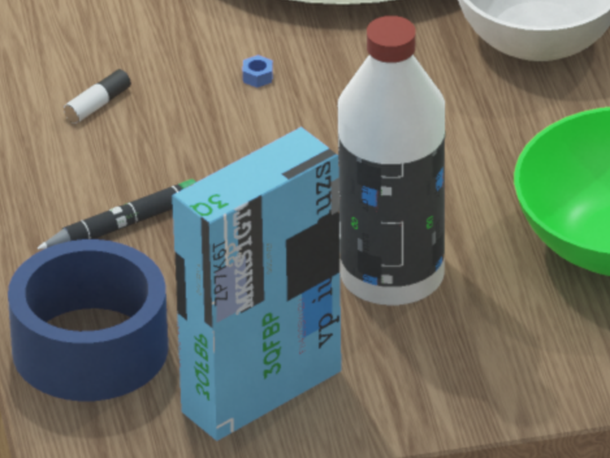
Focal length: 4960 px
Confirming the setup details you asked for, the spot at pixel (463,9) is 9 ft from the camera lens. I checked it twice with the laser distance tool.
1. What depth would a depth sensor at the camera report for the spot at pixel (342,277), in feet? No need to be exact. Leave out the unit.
9
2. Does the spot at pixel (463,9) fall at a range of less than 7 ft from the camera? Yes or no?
no
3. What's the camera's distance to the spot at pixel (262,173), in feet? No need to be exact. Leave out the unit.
8
